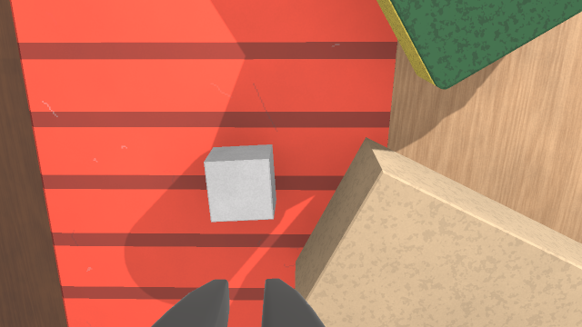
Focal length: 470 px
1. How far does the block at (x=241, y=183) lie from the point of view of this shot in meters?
roughly 0.22 m
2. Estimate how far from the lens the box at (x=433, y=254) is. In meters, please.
roughly 0.19 m
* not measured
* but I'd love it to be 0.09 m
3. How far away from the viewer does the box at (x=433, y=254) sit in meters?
roughly 0.19 m
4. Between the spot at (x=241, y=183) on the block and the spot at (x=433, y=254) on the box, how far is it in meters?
roughly 0.09 m
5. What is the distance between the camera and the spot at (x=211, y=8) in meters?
roughly 0.22 m
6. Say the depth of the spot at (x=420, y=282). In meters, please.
roughly 0.2 m
